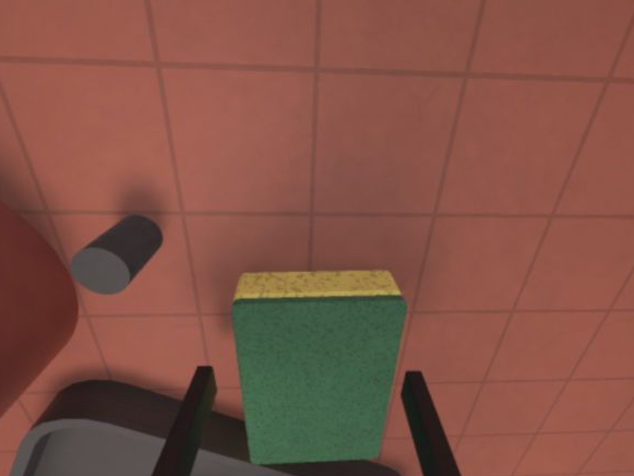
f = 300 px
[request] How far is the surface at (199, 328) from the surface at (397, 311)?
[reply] ~101 millimeters
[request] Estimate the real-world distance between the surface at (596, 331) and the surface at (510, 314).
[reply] ~57 millimeters
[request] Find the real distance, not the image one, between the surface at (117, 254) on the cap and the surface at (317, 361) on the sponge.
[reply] ~91 millimeters
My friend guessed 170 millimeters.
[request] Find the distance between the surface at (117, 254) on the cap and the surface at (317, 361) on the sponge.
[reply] ~91 millimeters
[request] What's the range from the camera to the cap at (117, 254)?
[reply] ~99 millimeters
